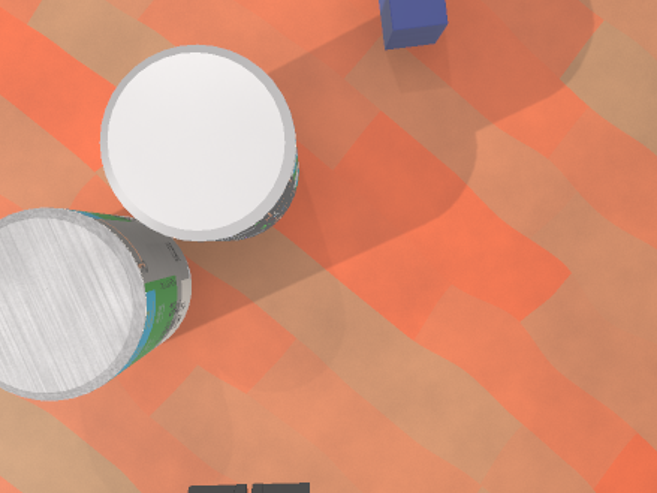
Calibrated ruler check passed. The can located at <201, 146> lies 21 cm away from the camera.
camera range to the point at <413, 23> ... 27.6 cm.
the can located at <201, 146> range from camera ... 21 cm.
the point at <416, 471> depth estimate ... 30.7 cm.
